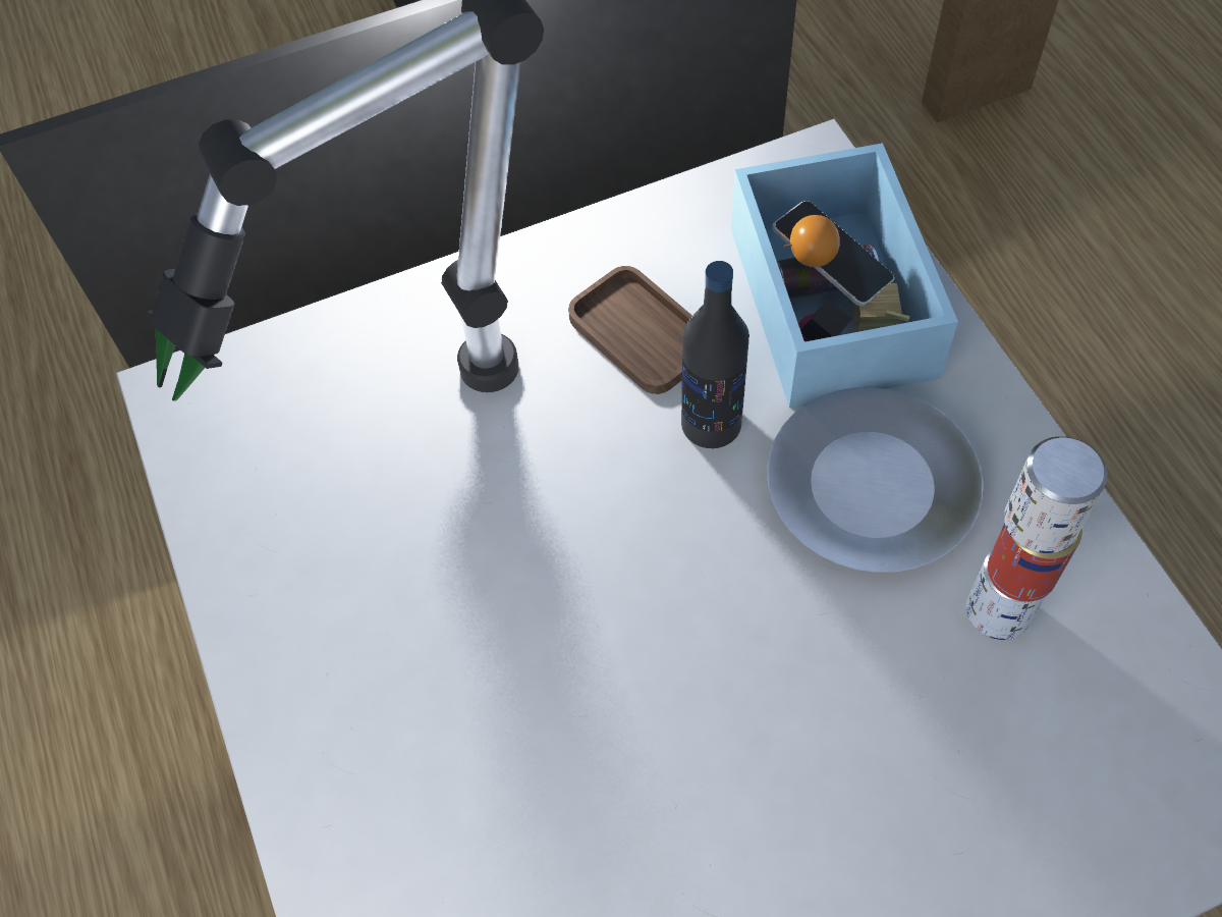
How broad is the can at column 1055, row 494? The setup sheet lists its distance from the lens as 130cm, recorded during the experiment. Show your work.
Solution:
Distance = 130.0 cm (your figure)
Opposite edges: (1019, 477), (1090, 512)
Apparent size = sqrt((1090 - 1019)**2 + (512 - 477)**2) = 79 px
Focal length ~ 1340 px
Physical size = distance * apparent size / focal length = 130.0 * 79 / 1340 = 7.7 cm
